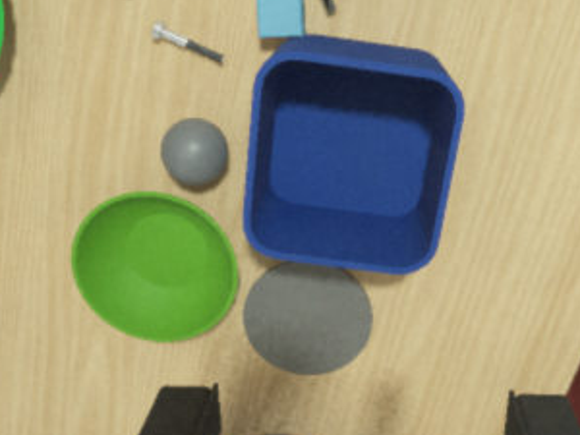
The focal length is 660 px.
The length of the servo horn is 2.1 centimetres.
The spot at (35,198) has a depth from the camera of 44.9 centimetres.
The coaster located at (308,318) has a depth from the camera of 45.6 centimetres.
